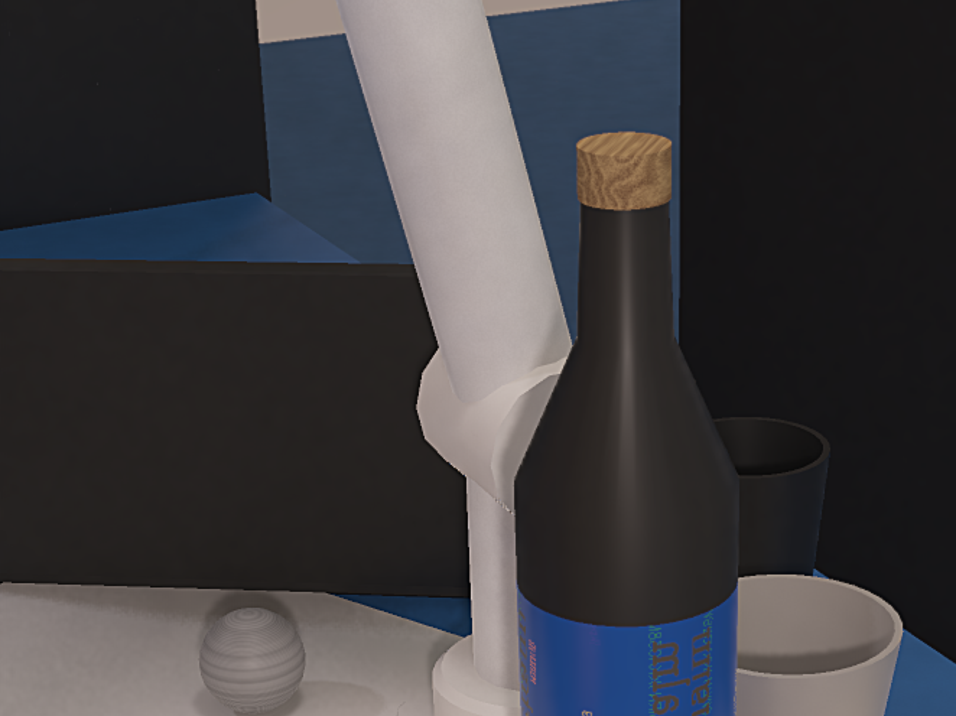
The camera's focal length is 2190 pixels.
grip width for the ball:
4.6 centimeters
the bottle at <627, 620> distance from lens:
71.7 centimeters
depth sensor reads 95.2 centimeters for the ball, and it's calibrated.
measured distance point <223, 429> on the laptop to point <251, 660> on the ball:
12.3 centimeters
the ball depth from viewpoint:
95.2 centimeters
